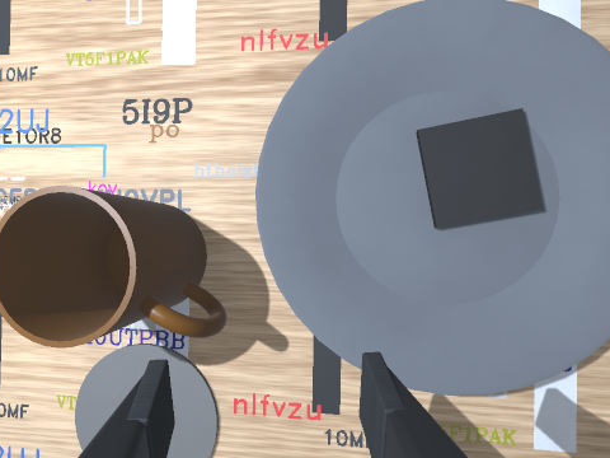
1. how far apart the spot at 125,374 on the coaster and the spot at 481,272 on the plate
9.8 in
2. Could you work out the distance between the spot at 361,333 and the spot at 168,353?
5.2 in
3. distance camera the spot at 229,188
11.9 in
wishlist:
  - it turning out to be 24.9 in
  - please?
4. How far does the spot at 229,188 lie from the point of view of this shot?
11.9 in
